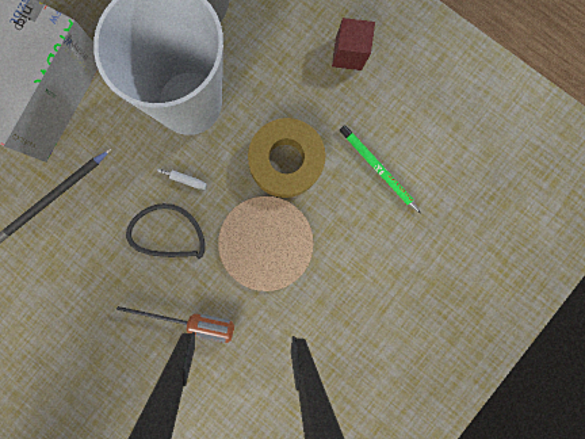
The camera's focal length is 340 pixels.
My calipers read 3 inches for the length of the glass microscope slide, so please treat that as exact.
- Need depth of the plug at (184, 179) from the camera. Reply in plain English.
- The depth of the plug at (184, 179) is 12.1 inches.
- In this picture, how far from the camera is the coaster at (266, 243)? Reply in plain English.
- The camera sees the coaster at (266, 243) at a depth of 12.4 inches.
